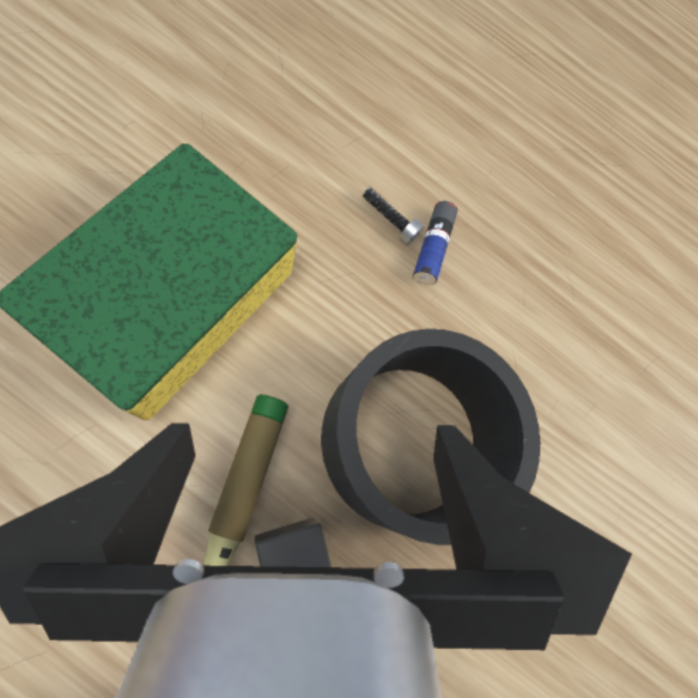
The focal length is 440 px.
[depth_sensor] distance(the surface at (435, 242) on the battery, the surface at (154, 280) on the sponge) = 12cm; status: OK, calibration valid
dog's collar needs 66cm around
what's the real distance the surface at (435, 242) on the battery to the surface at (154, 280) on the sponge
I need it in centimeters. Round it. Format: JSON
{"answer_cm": 12}
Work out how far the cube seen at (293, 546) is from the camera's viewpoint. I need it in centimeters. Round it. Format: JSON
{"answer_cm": 15}
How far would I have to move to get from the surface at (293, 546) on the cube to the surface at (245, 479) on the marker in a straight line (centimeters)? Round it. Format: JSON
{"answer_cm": 3}
